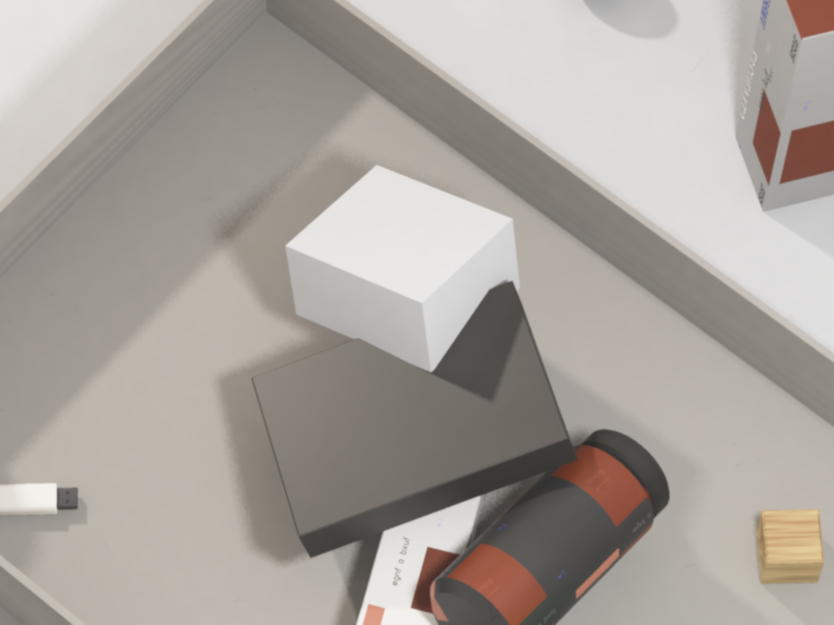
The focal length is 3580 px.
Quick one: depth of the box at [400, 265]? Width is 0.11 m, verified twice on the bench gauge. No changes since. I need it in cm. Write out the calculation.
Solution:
True span = 11.0 cm (your figure)
Endpoints: (308, 225), (481, 300)
Apparent span = √((481 − 308)² + (300 − 225)²) = 189 px
Depth = focal length × true span / apparent span = 3580 × 11.0 / 189 = 208.4 cm
